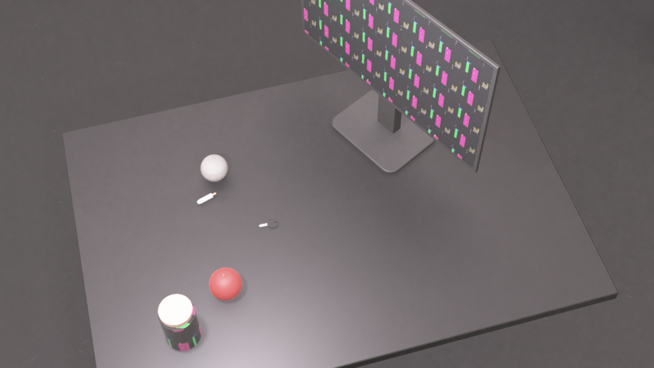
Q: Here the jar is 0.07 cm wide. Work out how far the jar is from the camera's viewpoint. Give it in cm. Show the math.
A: 0.07 cm can't be right, so I'll go by the picture.
Real size ≈ 7.2 cm
Endpoints: (162, 328), (196, 316)
Size in the image = √((196 − 162)² + (328 − 316)²) = 36 px
Focal length ≈ 920 px
Distance = focal length × real size ÷ size in the image = 920 × 7.2 ÷ 36 = 184.0 cm
